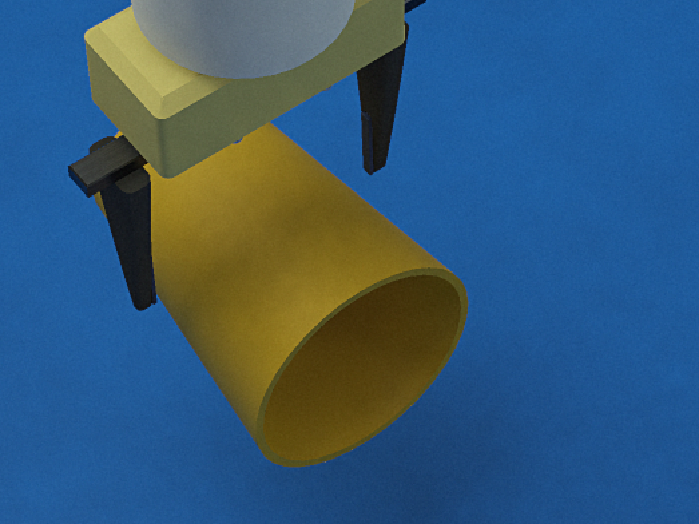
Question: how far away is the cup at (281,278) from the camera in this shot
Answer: Its depth is about 1.3 m.

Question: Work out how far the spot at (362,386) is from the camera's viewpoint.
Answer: 1.3 m, roughly.

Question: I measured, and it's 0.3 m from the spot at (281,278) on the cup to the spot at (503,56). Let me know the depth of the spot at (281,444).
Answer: That's 1.2 m.

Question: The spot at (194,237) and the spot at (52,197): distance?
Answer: I get 0.2 m.

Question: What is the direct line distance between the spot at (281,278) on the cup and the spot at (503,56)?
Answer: It comes to 0.3 m.

